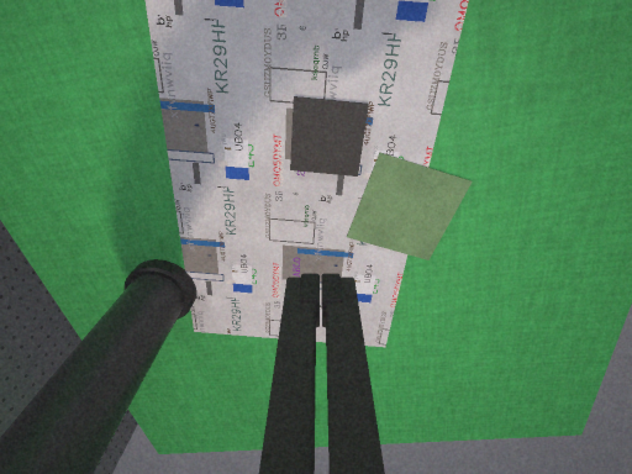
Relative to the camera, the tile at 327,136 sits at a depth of 346 millimetres.
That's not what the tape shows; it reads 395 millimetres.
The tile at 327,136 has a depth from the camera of 395 millimetres.
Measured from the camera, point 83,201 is 461 millimetres away.
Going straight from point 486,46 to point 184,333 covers 591 millimetres.
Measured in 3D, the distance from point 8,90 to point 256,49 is 301 millimetres.
